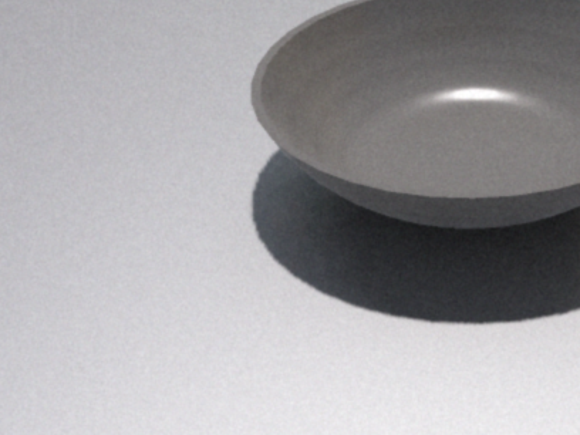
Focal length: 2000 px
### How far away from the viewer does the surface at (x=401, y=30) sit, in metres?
0.646 m.

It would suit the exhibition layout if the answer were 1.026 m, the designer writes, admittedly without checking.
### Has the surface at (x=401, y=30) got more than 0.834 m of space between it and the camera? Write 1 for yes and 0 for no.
0

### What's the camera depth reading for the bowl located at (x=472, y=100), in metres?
0.639 m.

